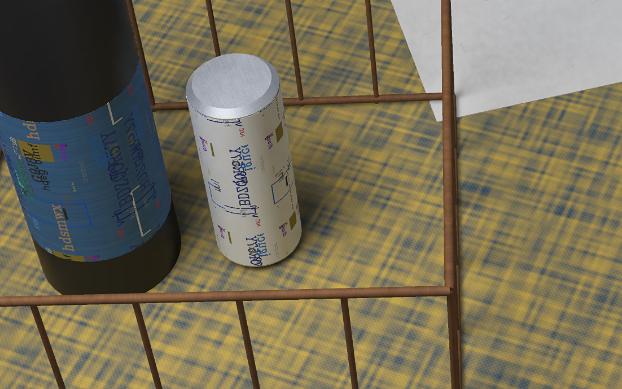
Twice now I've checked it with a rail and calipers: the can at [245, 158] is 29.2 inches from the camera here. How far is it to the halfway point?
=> It works out to 14.6 inches.
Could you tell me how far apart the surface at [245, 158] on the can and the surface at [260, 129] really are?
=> It comes to 0.7 inches.
